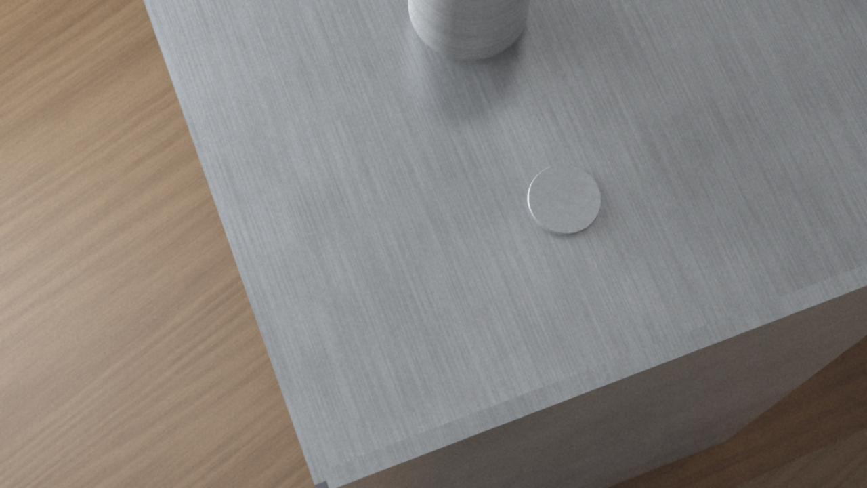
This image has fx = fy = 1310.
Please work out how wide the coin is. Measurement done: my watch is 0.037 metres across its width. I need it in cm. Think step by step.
Depth ~ 39.3 cm
Endpoints: (527, 199), (601, 199)
Size in pixels = 601 - 527 = 74 px
Physical size = depth * size in pixels / focal length = 39.3 * 74 / 1310 = 2.2 cm
